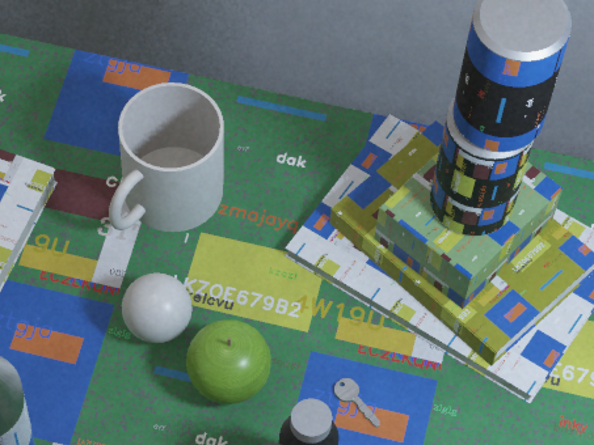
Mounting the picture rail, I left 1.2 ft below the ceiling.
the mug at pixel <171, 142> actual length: 0.4 ft.
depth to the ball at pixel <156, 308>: 4.7 ft.
